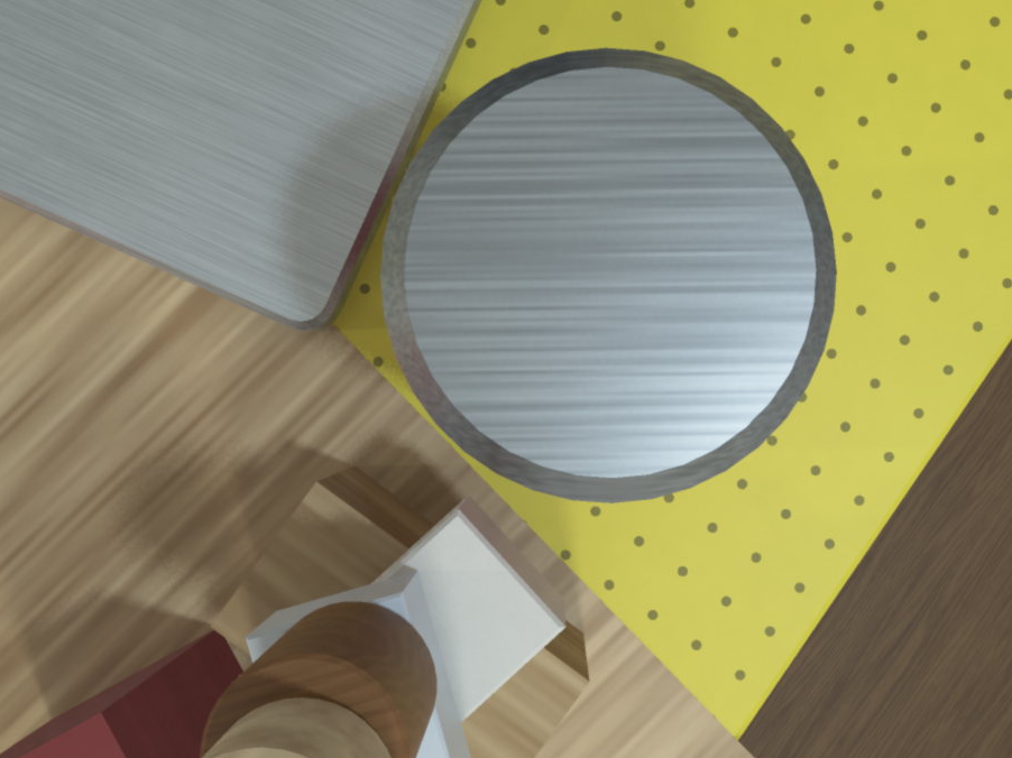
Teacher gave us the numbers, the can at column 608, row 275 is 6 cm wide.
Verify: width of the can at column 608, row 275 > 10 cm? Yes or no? No
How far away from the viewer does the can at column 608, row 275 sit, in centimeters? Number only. 14
